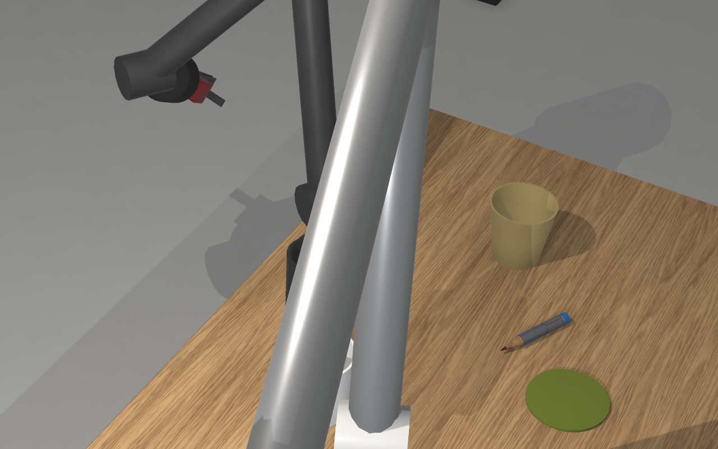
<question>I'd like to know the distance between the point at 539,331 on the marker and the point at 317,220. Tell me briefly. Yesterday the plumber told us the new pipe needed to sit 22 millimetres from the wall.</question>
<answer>roughly 758 millimetres</answer>
